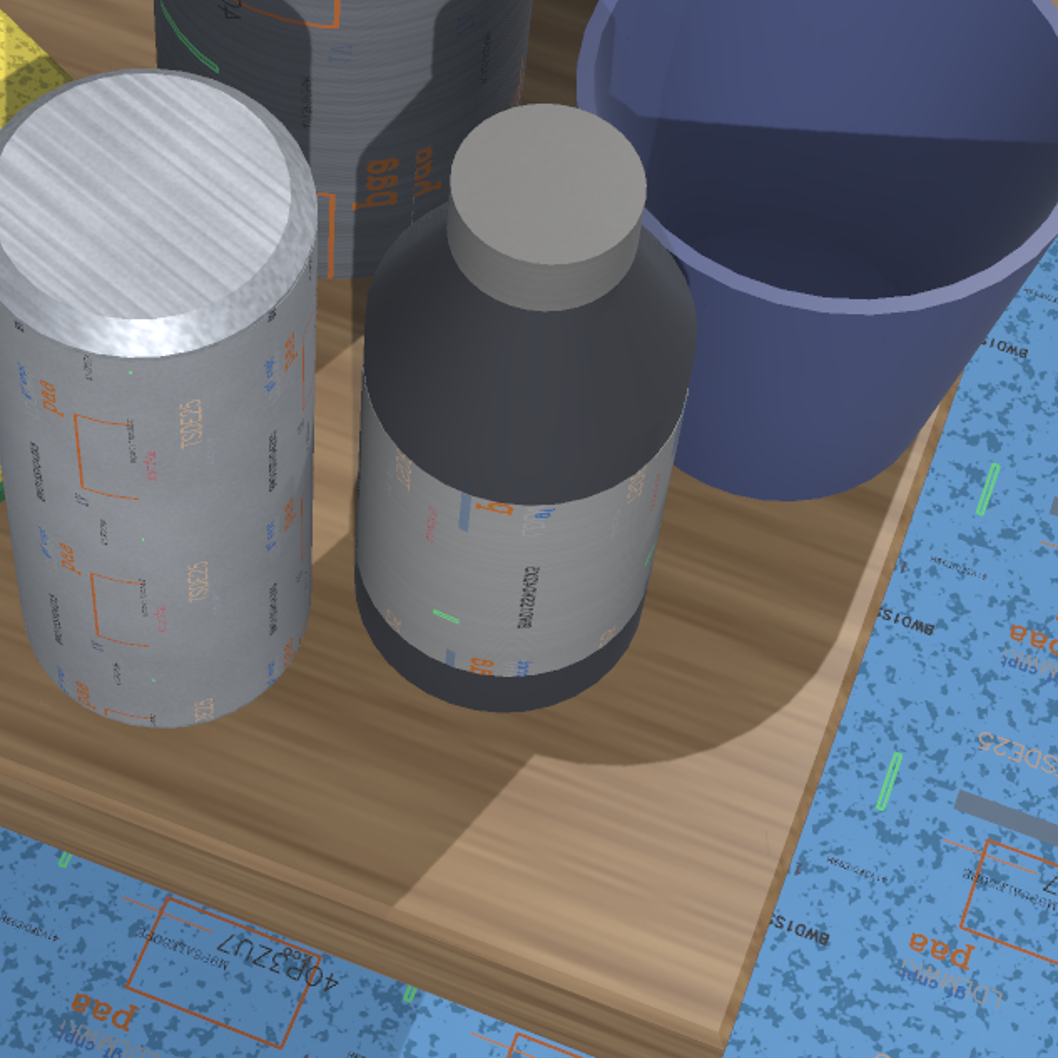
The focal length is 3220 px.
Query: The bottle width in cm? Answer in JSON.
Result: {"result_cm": 5.2}
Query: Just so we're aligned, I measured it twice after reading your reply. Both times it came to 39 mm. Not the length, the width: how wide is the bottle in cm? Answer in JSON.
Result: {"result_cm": 3.9}
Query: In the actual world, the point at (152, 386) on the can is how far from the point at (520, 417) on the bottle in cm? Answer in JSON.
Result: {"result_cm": 4.6}
